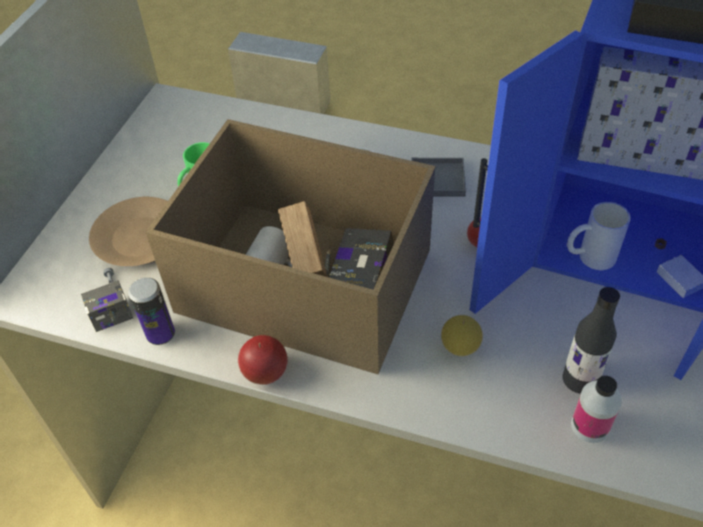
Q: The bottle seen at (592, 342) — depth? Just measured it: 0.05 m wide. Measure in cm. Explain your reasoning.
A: Real size = 5.0 cm (from the question)
Edges: (575, 333), (612, 346)
Apparent size = sqrt((612 - 575)**2 + (346 - 333)**2) = 39 px
Focal length ~ 790 px
Distance from the camera = focal length * real size / apparent size = 790 * 5.0 / 39 = 101.3 cm
